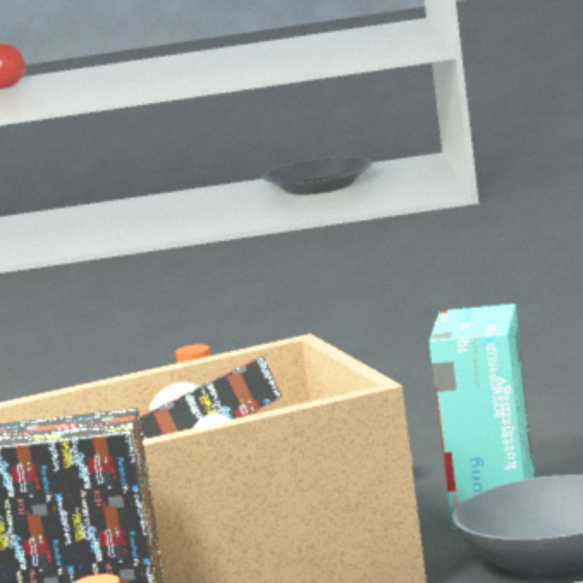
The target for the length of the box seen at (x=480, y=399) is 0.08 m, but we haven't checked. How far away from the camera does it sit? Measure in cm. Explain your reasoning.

Real span ≈ 15.1 cm
Edges: (470, 308), (490, 487)
Apparent span = sqrt((490 - 470)^2 + (487 - 308)^2) = 180 px
Focal length ≈ 2810 px
Depth = focal length * real span / apparent span = 2810 * 15.1 / 180 = 235.7 cm
